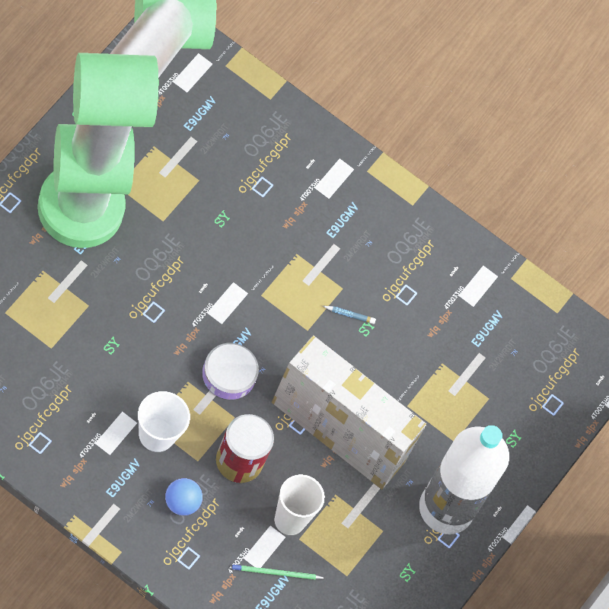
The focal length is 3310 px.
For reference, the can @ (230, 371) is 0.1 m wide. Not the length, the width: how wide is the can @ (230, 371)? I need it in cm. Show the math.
Physical span = 10.0 cm (your figure)
There's nothing to calculate: the width is 10.0 cm.
